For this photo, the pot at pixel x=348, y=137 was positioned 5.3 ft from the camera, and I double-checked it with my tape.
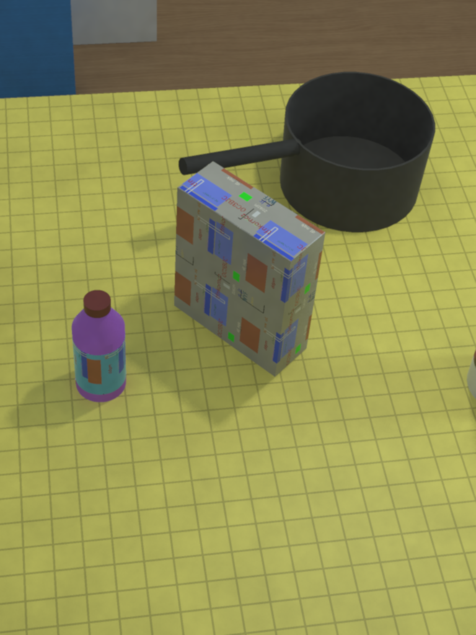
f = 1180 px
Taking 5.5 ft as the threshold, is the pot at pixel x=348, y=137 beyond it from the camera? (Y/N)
N
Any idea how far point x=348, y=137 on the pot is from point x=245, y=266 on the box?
1.4 ft
